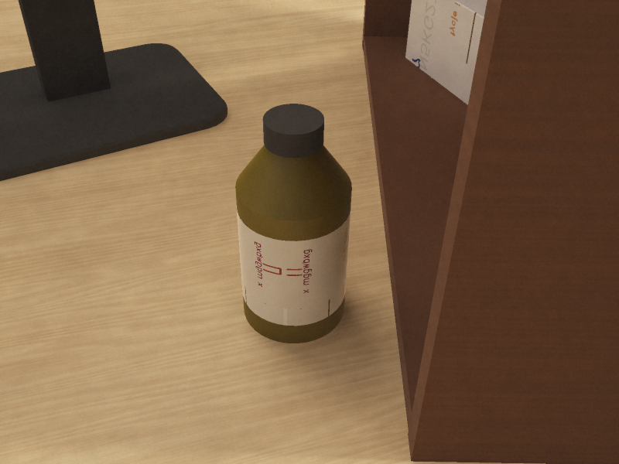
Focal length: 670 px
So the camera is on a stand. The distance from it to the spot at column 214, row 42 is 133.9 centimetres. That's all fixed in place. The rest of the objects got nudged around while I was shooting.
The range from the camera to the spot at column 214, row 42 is 133.9 centimetres.
